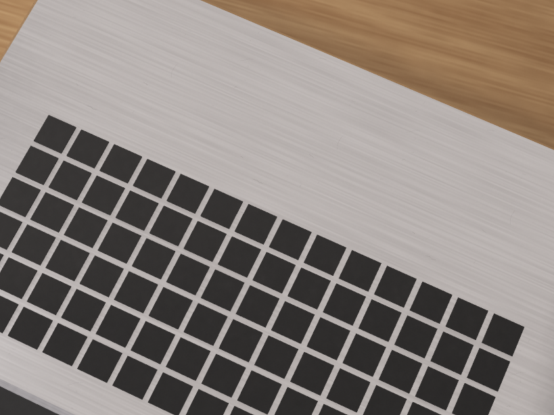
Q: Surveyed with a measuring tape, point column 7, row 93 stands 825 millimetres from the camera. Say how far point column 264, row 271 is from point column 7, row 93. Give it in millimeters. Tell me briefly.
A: I get 216 millimetres.
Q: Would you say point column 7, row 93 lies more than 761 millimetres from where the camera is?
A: Yes.
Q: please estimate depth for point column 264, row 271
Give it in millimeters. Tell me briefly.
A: The depth is 783 millimetres.
